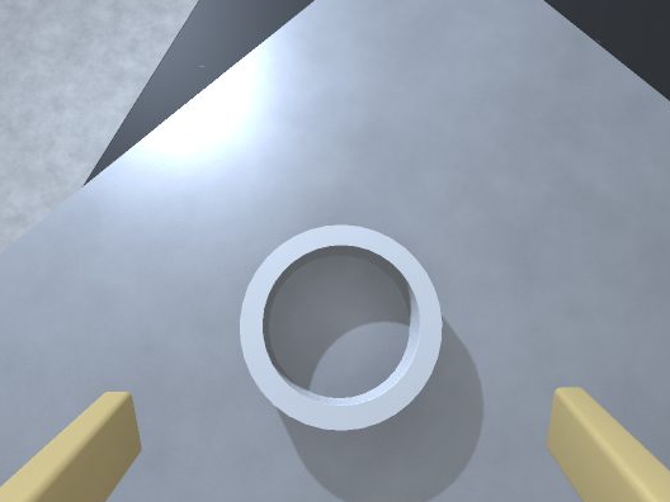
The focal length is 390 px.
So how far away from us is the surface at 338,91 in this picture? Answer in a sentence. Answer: The surface at 338,91 sits about 0.243 metres away.
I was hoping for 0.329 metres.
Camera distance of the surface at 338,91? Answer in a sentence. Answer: The depth is 0.243 metres.
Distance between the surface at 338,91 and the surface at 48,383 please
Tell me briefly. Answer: 0.223 metres
